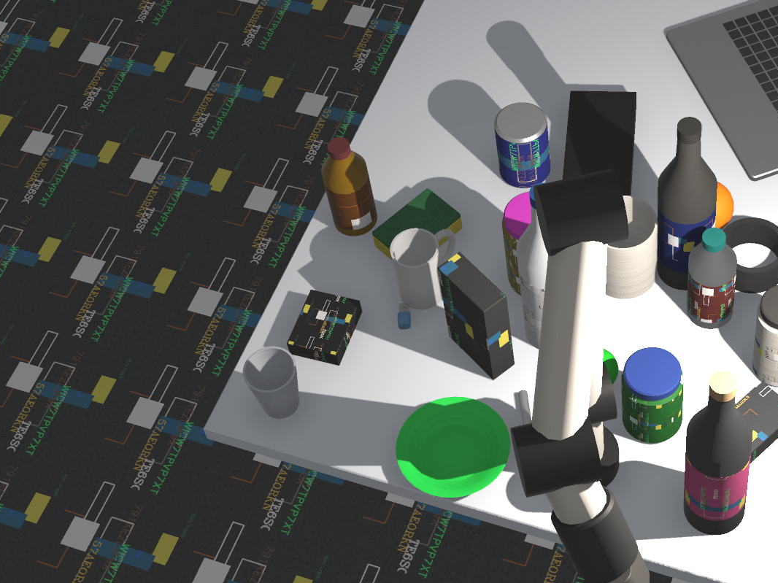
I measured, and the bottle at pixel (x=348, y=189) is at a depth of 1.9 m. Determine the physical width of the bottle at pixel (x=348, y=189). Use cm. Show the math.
Depth = 190.0 cm, as given
Edge pixels: (326, 191), (369, 181)
Size in the image = √((369 - 326)² + (191 - 181)²) = 44 px
Focal length ≈ 1680 px
True size = depth × size in the image / focal length = 190.0 × 44 / 1680 = 5.0 cm
